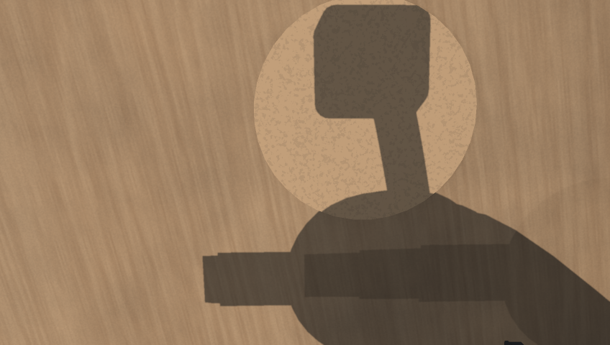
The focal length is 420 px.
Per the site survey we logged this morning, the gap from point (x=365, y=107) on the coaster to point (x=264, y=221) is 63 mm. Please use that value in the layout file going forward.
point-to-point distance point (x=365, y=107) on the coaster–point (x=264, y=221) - 63 mm
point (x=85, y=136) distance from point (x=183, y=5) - 66 mm
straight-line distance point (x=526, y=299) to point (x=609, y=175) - 64 mm
